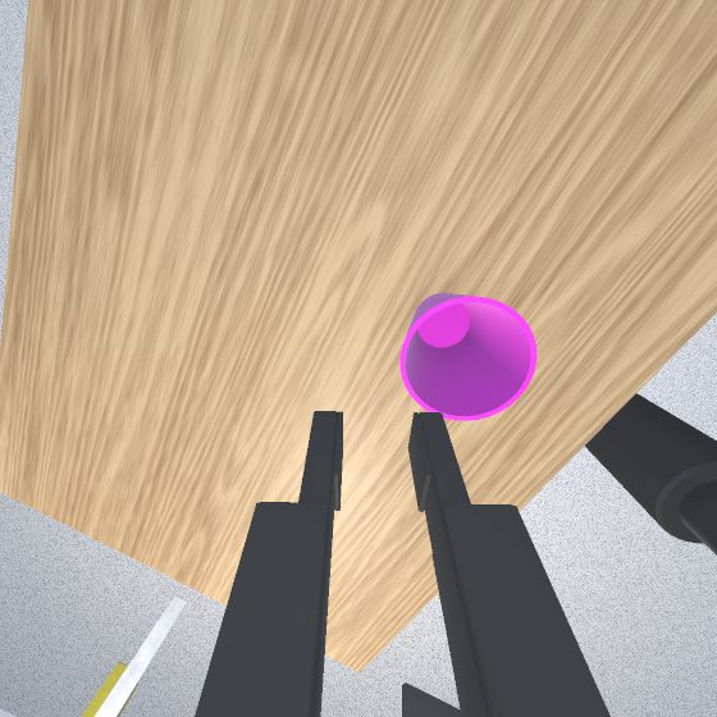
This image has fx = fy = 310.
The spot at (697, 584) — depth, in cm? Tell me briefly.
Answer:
In camera coordinates, the spot at (697, 584) has a depth of 125.7cm.
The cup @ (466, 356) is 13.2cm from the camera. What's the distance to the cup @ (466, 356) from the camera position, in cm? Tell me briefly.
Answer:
The camera is separated from the cup @ (466, 356) by 13.2cm.
